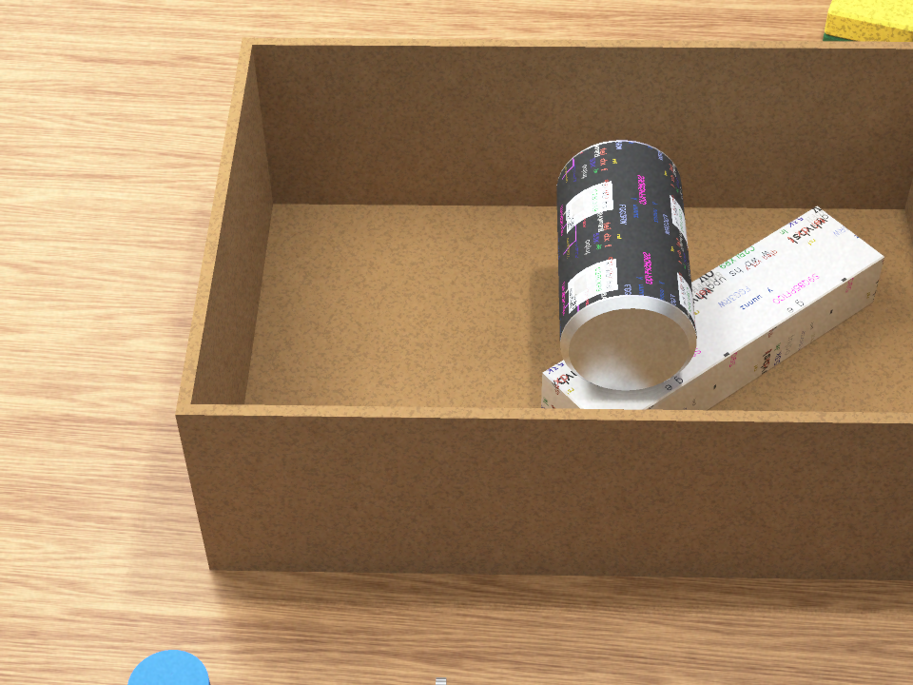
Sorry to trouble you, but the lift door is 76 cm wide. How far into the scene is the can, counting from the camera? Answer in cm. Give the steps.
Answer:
Physical size ≈ 6.4 cm
Endpoints: (558, 268), (688, 262)
Size in the image = √((688 − 558)² + (268 − 262)²) = 130 px
Focal length ≈ 1650 px
Distance = focal length × physical size / size in the image = 1650 × 6.4 / 130 = 81.2 cm
